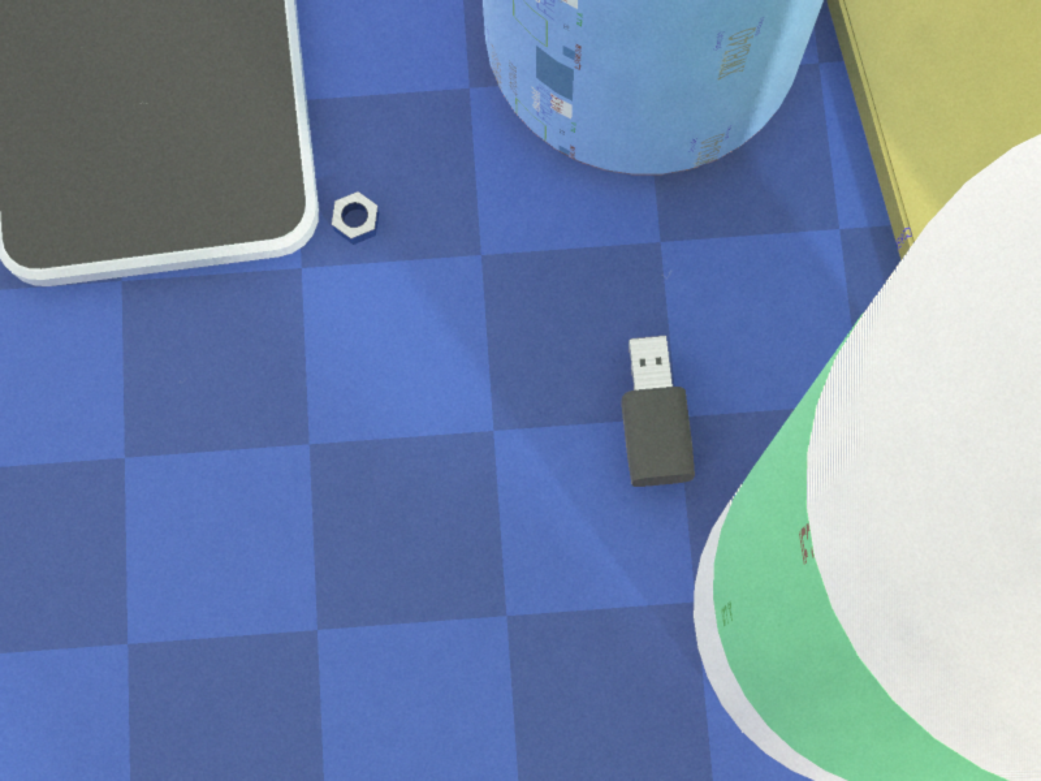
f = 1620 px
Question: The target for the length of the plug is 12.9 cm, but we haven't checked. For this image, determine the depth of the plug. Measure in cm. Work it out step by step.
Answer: Physical span ~ 3.2 cm
Edges: (646, 338), (663, 483)
Span in the image = sqrt((663 - 646)**2 + (483 - 338)**2) = 146 px
Depth = focal length * physical span / span in the image = 1620 * 3.2 / 146 = 35.5 cm
